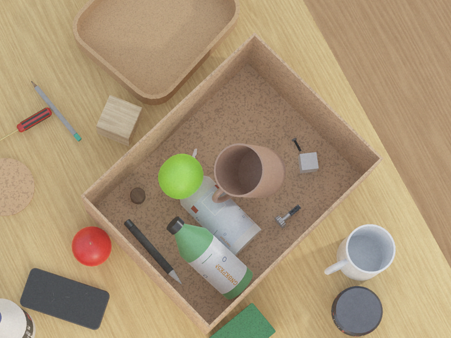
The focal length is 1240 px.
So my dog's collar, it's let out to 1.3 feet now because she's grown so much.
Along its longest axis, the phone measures 0.5 feet.
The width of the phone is 0.2 feet.
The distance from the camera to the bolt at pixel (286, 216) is 7.1 feet.
